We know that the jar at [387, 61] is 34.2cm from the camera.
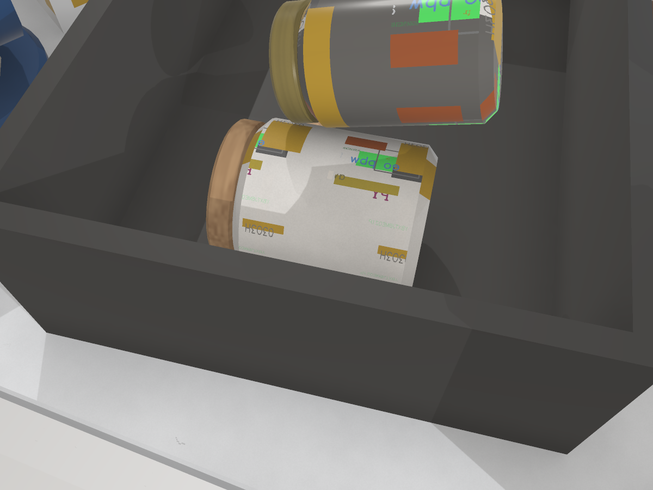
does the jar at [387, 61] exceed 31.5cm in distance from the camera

yes

